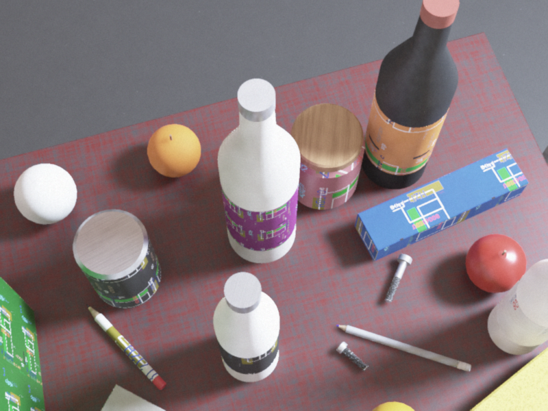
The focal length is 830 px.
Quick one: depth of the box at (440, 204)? roughly 90.7 cm
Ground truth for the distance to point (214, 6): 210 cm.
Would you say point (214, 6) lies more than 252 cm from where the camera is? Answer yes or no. no
